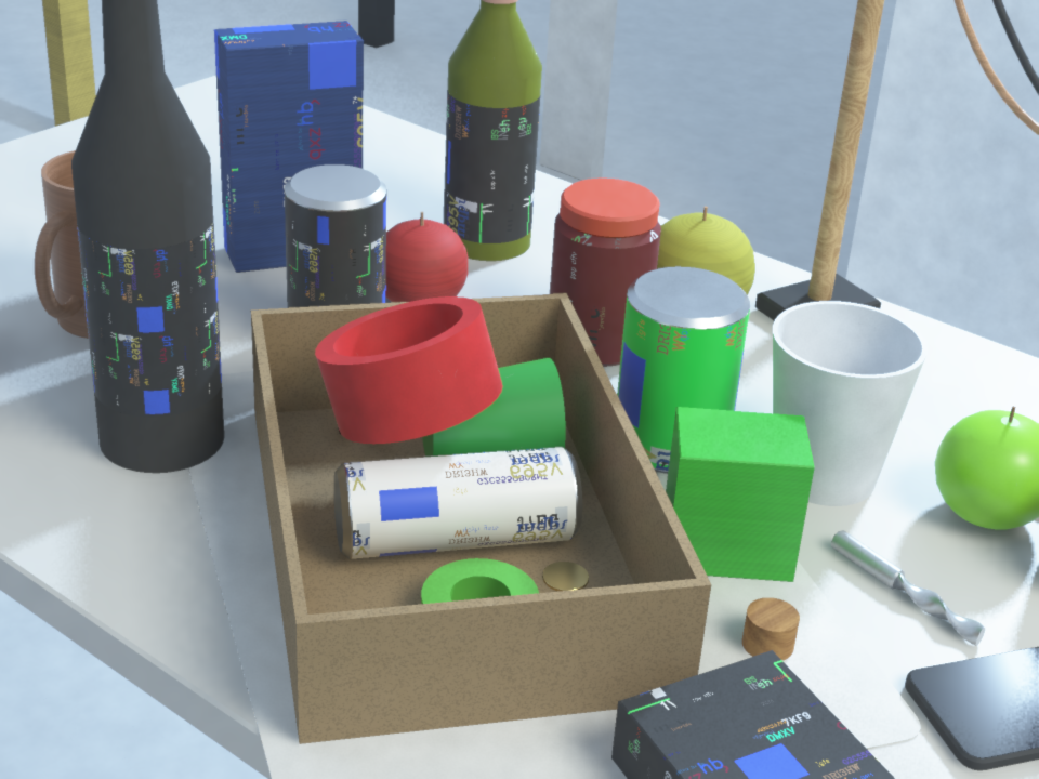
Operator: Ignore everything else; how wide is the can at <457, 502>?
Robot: 5.1 centimeters
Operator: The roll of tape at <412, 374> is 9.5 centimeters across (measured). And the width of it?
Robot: 9.5 centimeters
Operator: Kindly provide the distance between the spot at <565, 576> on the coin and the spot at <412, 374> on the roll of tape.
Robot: 14.1 centimeters
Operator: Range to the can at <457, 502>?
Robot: 86.5 centimeters
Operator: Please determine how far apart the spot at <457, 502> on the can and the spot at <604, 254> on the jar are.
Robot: 24.4 centimeters
